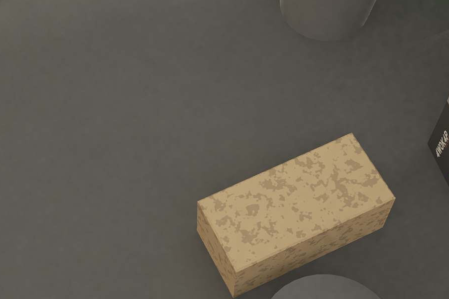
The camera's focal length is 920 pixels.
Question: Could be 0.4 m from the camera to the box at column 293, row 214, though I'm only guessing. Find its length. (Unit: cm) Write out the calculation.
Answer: Depth: about 39.4 cm
Endpoints: (209, 252), (378, 172)
Size in pixels = sqrt((378 - 209)^2 + (252 - 172)^2) = 187 px
True size = depth * size in pixels / focal length = 39.4 * 187 / 920 = 8.0 cm
